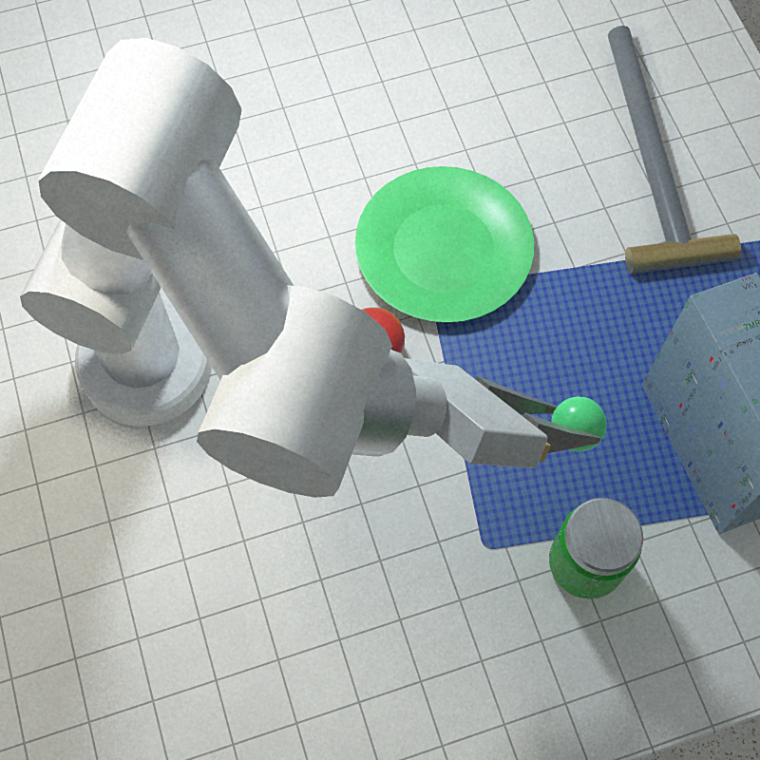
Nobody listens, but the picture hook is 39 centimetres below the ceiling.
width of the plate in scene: 17.9 centimetres
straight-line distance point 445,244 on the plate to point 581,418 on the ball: 34.6 centimetres
